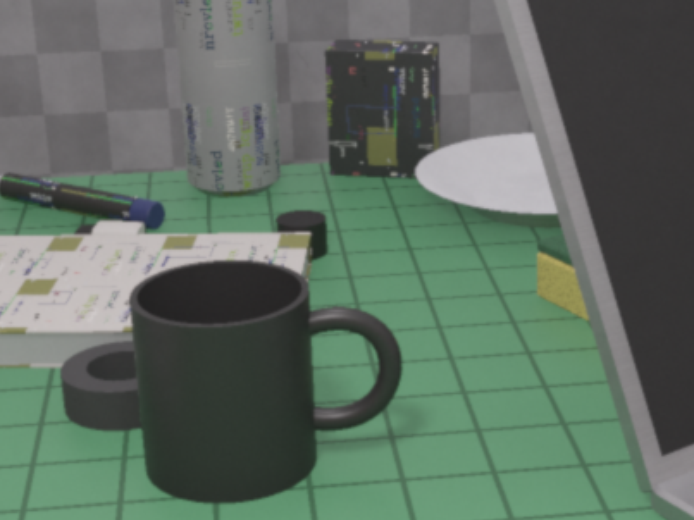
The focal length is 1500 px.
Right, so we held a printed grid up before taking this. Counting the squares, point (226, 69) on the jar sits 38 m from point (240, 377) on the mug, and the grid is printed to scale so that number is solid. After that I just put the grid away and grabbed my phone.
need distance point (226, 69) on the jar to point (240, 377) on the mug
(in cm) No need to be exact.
I think there's been a mix-up: it looks like 38 cm, not 38 m.
